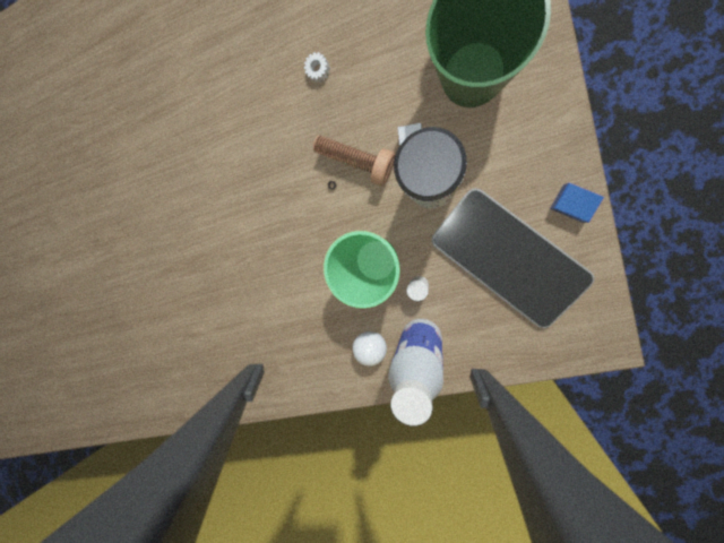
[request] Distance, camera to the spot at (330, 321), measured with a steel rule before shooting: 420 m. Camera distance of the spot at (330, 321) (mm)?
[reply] About 420 mm, going by the photo. Is 420 m a typo?
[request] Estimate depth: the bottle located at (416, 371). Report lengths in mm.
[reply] 272 mm
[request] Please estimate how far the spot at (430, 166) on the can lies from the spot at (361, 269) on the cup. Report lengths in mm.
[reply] 181 mm
